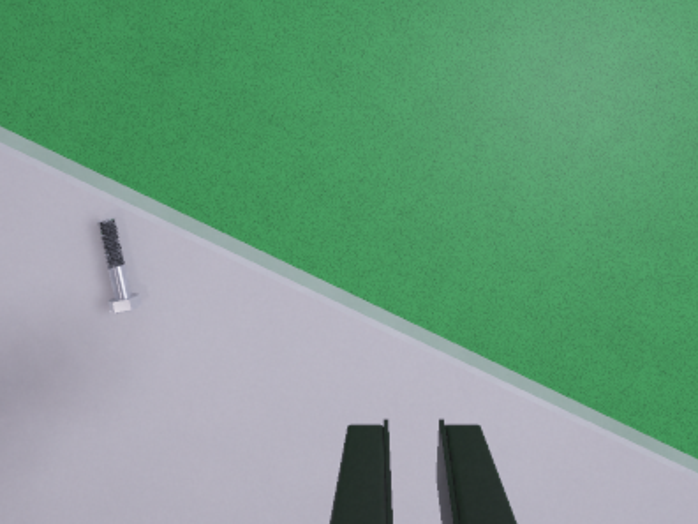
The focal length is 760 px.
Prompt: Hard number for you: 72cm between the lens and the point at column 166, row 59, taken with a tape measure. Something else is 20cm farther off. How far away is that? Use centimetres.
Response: Going by the figure you gave, it's 92cm.

